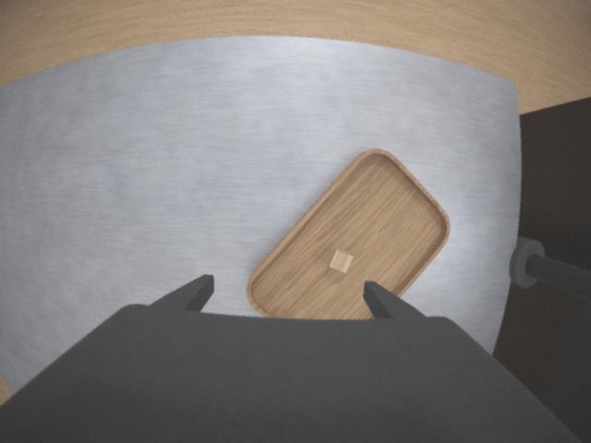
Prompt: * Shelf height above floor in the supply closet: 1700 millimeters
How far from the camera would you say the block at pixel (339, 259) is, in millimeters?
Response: 365 millimeters

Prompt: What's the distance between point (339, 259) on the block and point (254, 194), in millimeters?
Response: 140 millimeters

